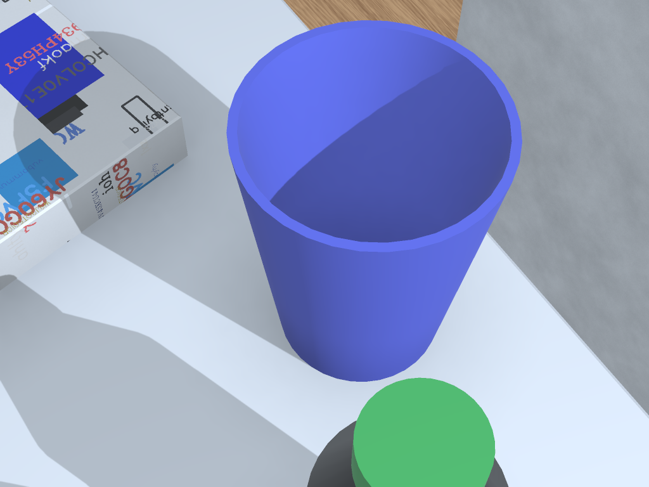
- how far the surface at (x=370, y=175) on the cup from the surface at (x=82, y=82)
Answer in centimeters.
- 12.7 centimeters
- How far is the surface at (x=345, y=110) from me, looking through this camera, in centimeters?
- 34.4 centimeters
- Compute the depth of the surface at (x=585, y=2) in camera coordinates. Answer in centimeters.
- 82.7 centimeters
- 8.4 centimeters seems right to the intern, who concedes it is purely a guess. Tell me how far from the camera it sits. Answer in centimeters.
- 82.7 centimeters
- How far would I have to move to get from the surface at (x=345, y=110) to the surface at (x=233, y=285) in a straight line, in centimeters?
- 8.7 centimeters
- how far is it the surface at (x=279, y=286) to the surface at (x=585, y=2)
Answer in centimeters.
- 58.3 centimeters
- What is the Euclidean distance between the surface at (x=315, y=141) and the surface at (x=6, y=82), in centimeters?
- 14.1 centimeters
